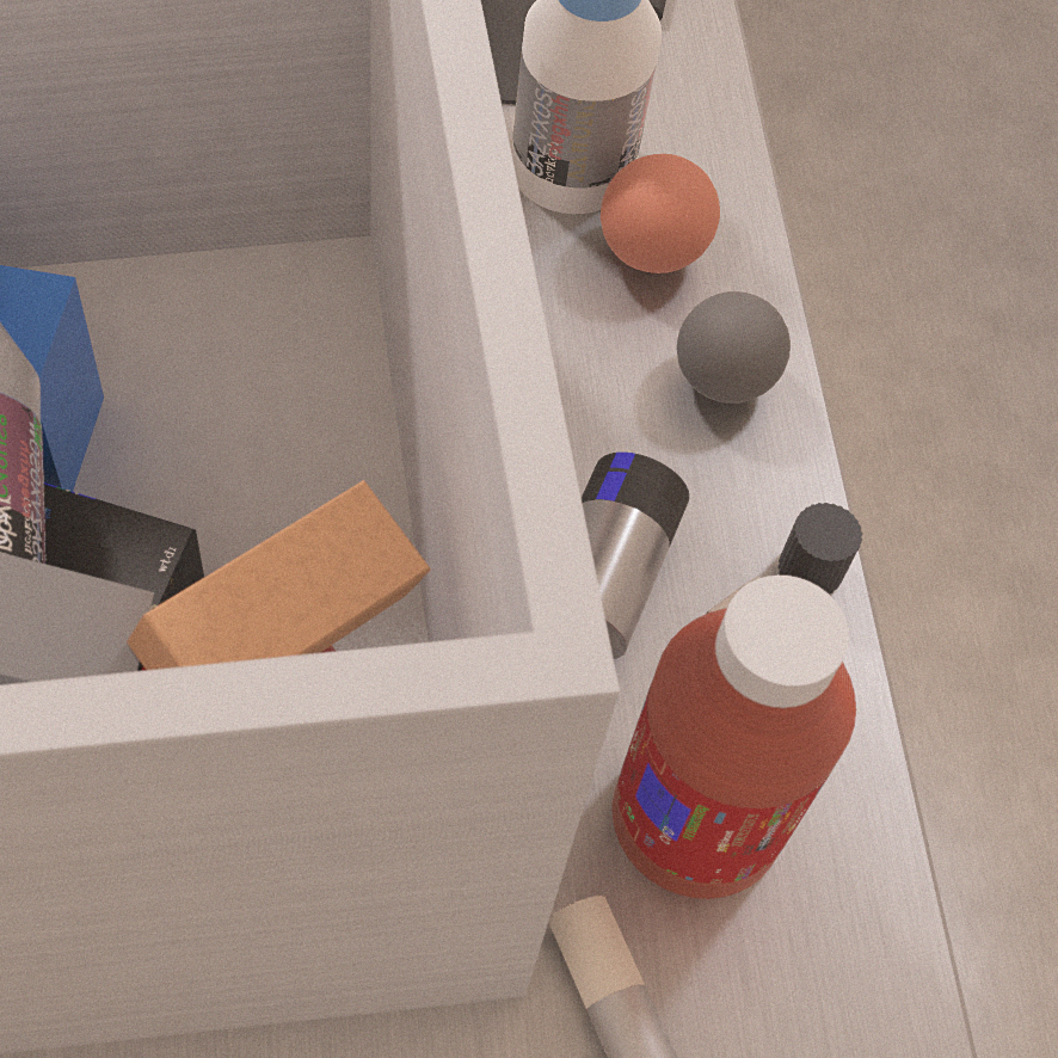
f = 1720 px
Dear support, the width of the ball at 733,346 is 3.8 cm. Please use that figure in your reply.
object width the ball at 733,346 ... 3.8 cm
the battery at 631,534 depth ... 55.1 cm
